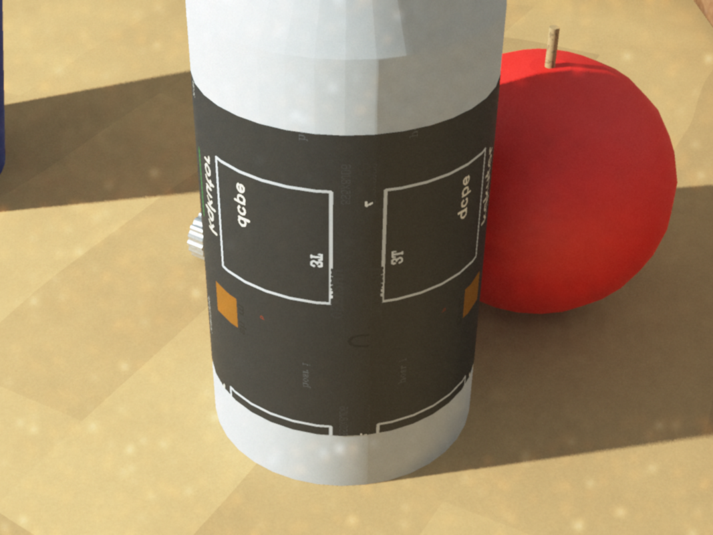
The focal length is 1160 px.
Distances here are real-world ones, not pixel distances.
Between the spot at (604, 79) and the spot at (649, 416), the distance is 8 cm.
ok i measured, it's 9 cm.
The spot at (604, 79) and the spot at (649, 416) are 9 cm apart.
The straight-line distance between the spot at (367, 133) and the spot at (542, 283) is 10 cm.
